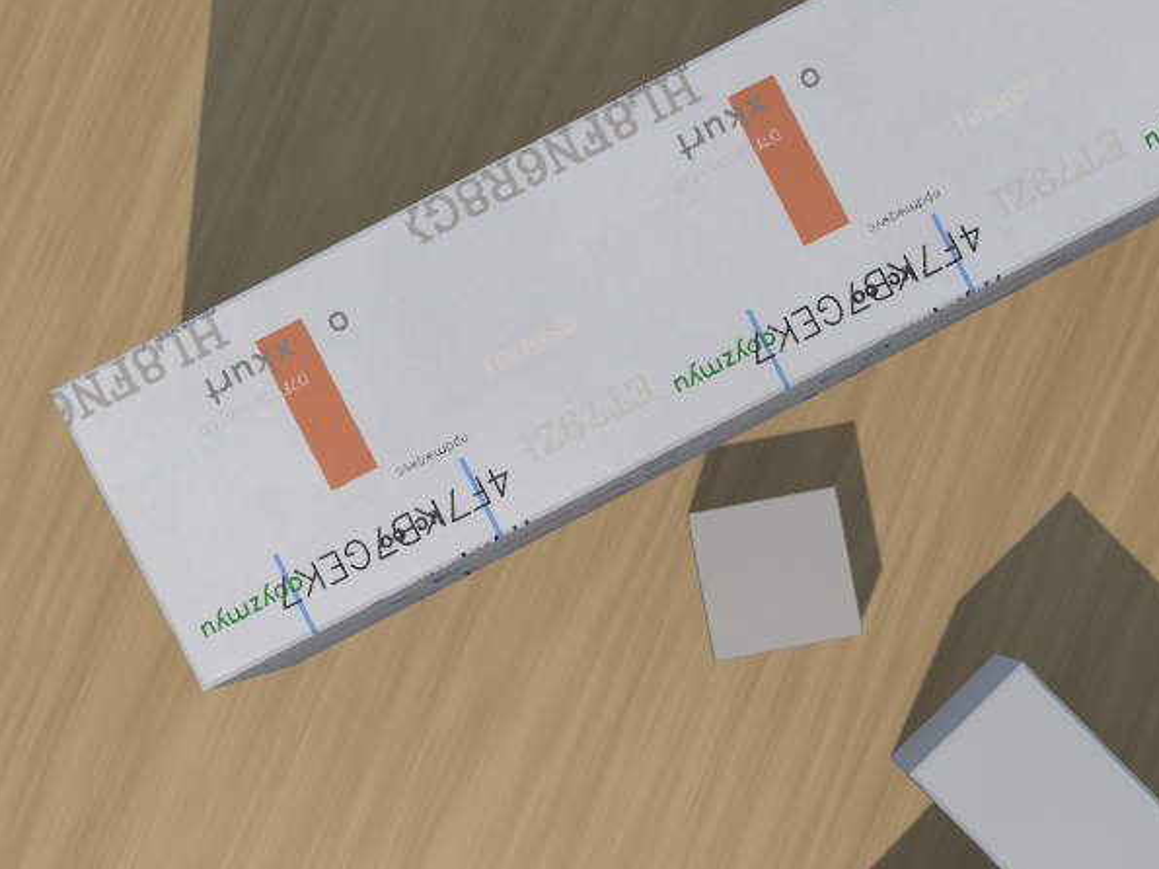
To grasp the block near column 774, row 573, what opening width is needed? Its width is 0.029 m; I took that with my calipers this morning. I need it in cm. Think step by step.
True size = 2.9 cm (your figure)
So the width is 2.9 cm.
